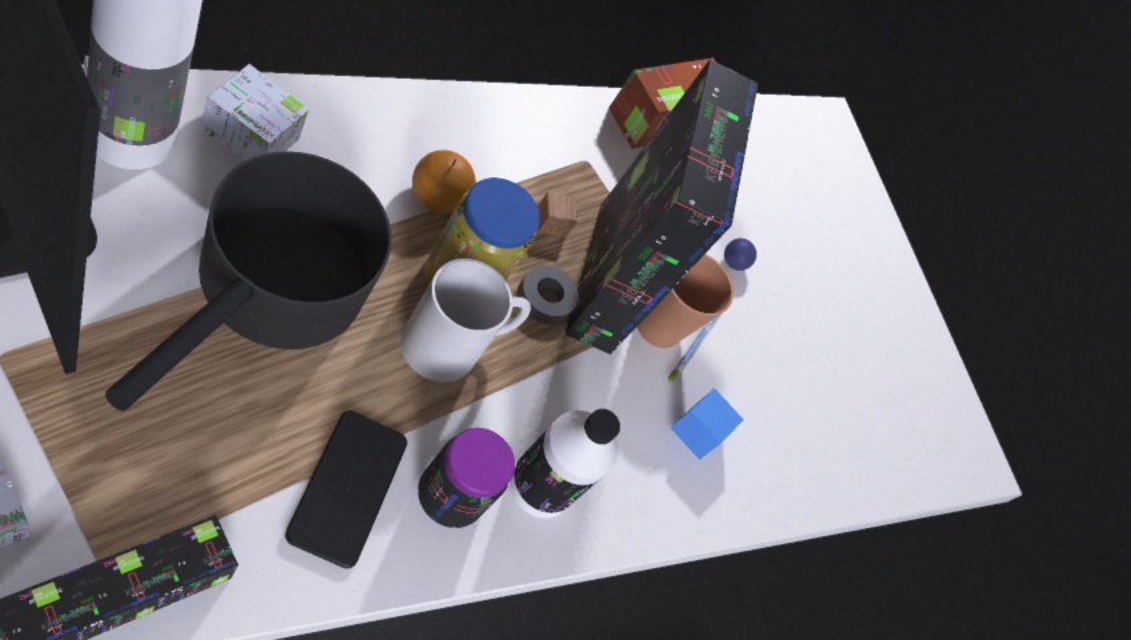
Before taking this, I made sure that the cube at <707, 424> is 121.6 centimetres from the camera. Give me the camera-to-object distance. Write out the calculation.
Distance = 121.6 cm (your figure)
Answer: 121.6 cm
